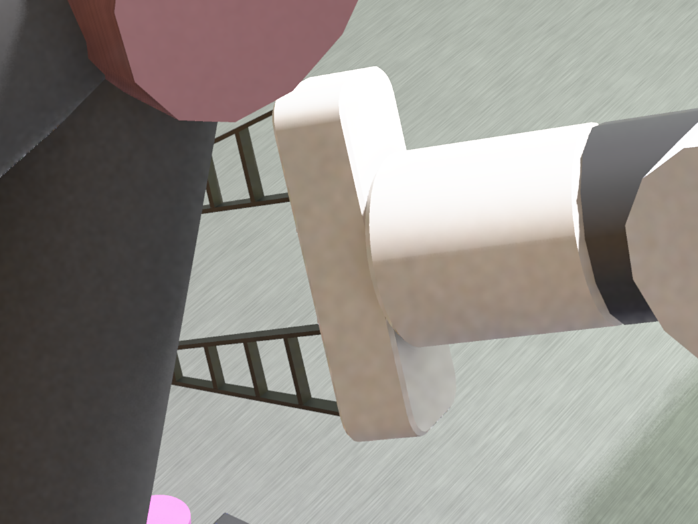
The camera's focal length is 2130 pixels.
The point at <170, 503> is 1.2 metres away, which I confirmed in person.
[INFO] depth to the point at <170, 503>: 1.2 metres
